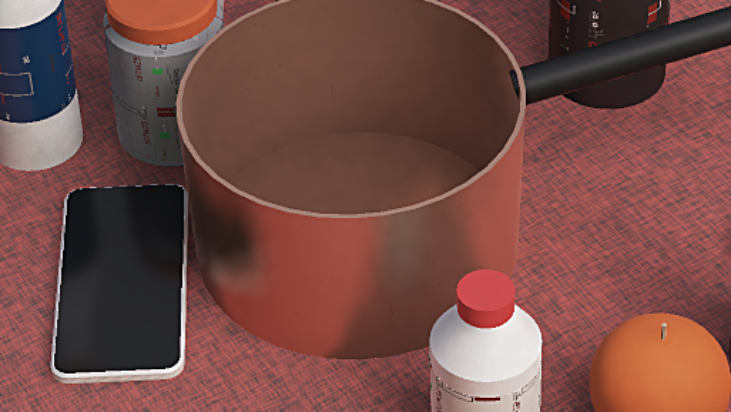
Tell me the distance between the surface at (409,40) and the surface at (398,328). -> 0.19 meters
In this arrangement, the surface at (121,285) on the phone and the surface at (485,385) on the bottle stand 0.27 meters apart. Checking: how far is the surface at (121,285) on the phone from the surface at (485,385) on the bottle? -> 0.27 meters
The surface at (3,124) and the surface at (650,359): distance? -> 0.45 meters
